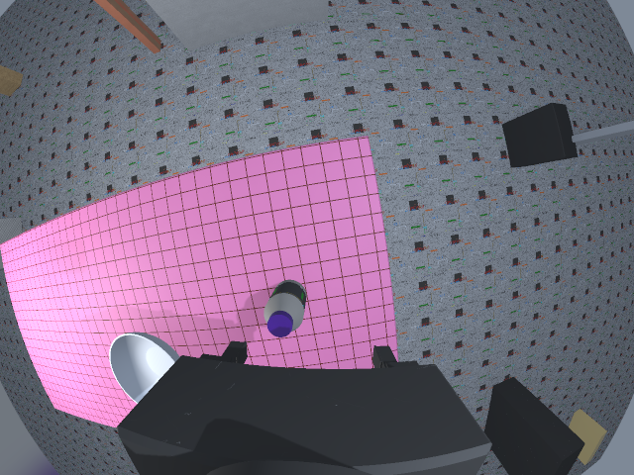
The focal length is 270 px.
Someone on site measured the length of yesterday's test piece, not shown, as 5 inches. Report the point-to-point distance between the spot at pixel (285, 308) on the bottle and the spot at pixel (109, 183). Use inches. Around 63 inches
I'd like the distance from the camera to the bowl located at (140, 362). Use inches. Around 17 inches
